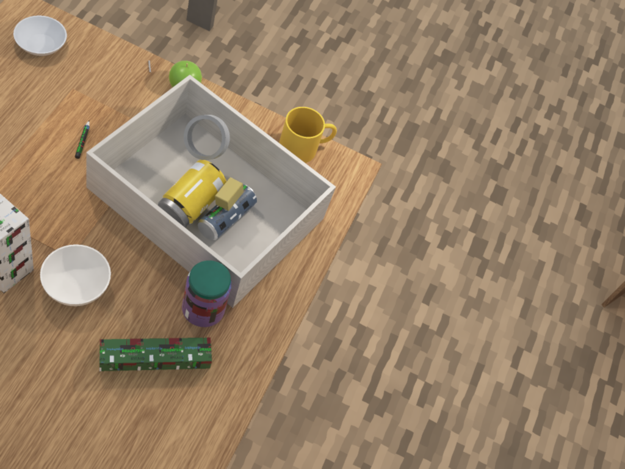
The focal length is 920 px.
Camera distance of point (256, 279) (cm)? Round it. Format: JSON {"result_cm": 183}
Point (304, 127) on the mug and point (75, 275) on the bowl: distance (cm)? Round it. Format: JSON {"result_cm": 61}
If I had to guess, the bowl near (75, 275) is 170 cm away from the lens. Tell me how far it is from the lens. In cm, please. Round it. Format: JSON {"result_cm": 178}
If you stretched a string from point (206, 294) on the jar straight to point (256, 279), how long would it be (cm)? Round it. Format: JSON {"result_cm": 17}
